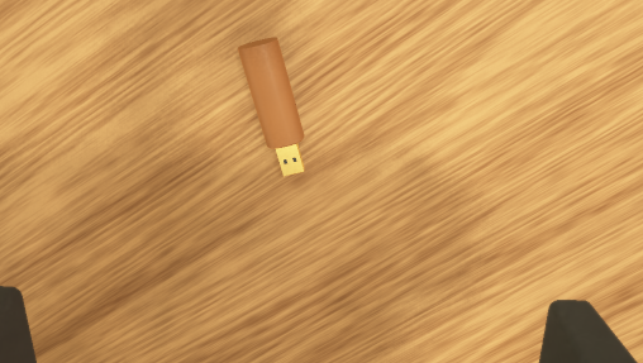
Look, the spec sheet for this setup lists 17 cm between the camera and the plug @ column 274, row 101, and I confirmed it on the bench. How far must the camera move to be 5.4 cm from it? 11.6 cm.
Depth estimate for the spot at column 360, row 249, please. 20 cm.
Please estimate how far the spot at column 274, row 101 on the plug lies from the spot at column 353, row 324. 8.8 cm.
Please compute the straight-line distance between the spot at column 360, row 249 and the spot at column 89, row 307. 9.6 cm.
